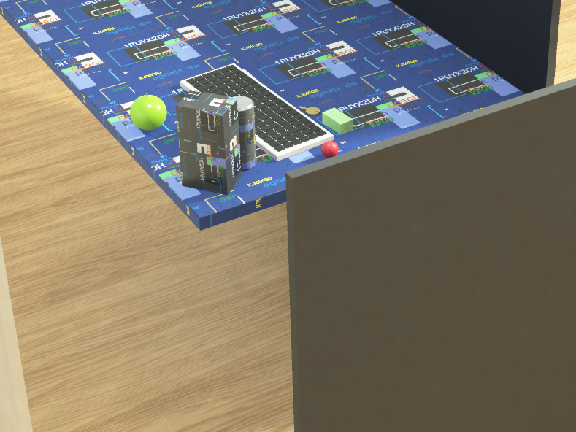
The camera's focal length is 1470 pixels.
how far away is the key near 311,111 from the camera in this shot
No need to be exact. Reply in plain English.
Maybe 2.9 meters.
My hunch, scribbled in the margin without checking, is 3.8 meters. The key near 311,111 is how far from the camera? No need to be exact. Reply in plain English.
2.9 meters, roughly.
